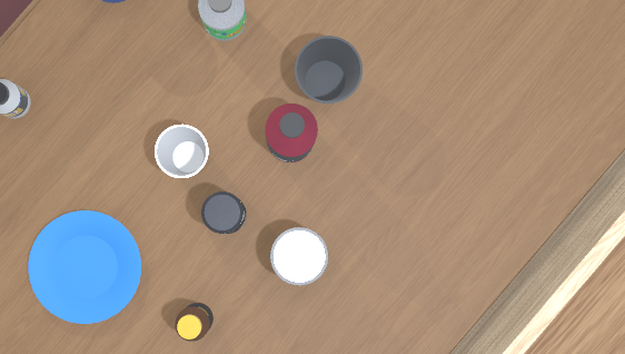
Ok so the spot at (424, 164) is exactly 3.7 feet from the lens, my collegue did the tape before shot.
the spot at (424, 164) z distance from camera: 3.7 feet
